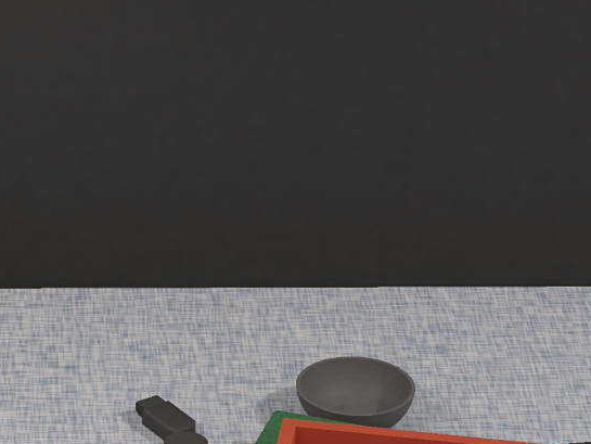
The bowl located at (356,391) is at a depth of 2.87 m.
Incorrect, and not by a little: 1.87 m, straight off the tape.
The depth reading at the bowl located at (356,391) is 1.87 m.
